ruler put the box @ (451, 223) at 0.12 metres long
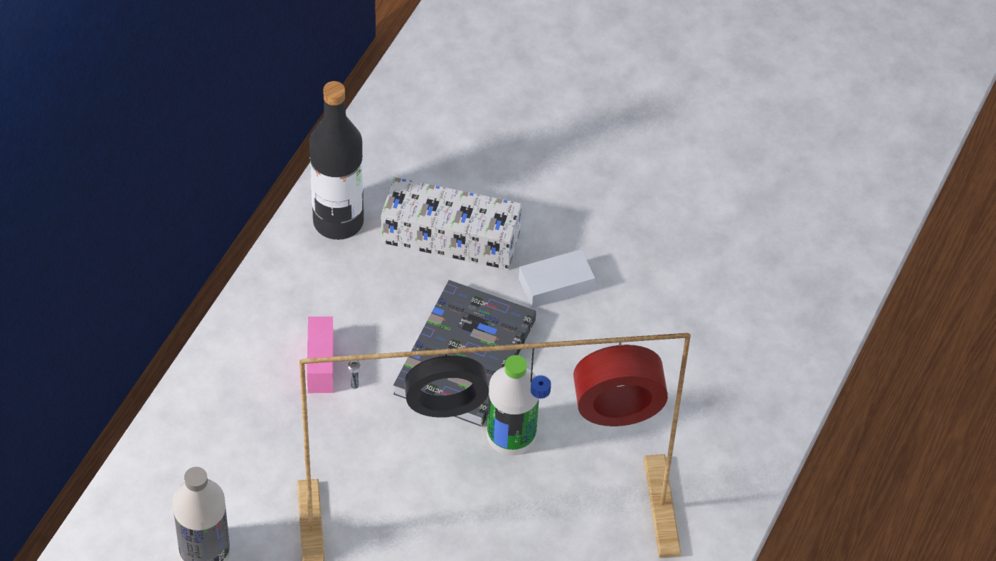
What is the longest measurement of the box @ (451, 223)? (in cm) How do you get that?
Actual size = 12.0 cm (as stated)
No estimate is needed, so the answer is 12.0 cm.
